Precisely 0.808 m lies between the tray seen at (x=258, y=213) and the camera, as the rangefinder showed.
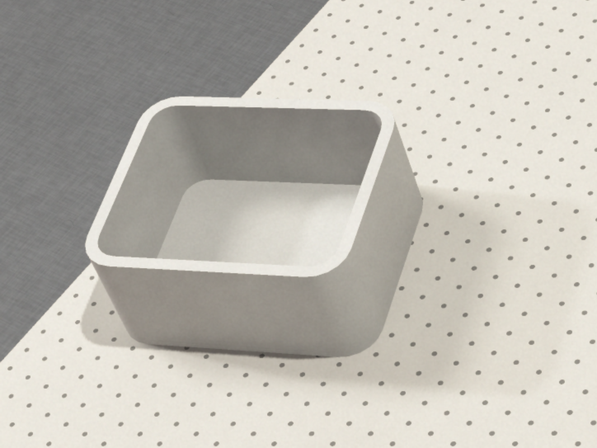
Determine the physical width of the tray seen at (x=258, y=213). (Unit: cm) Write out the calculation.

Depth ≈ 80.8 cm (given)
Endpoints: (98, 211), (414, 233)
Size in pixels = √((414 − 98)² + (233 − 211)²) = 317 px
Focal length ≈ 2300 px
Actual size = depth × size in pixels ÷ focal length = 80.8 × 317 ÷ 2300 = 11.1 cm
